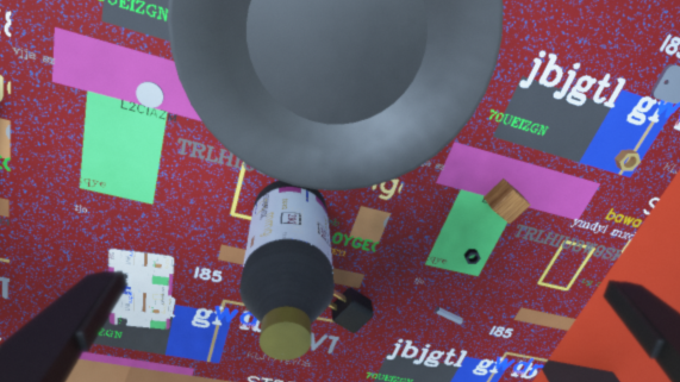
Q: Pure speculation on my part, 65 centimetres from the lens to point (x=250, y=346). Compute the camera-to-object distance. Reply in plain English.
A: Somewhere near 48.1 centimetres.
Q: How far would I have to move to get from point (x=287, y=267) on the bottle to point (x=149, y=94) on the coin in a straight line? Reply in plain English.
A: I get 16.9 centimetres.
